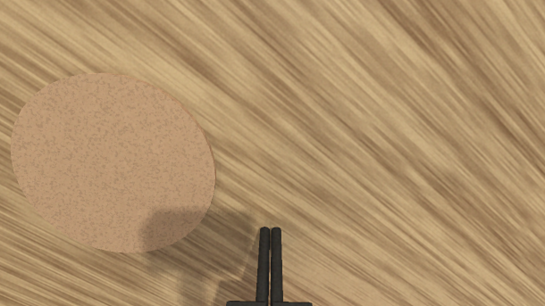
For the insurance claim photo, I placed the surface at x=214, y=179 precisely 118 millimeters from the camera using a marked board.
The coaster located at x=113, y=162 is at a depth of 112 millimeters.
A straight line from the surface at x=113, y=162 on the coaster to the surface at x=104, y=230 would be 36 millimeters long.
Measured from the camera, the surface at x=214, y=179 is 118 millimeters away.
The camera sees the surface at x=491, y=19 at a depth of 106 millimeters.
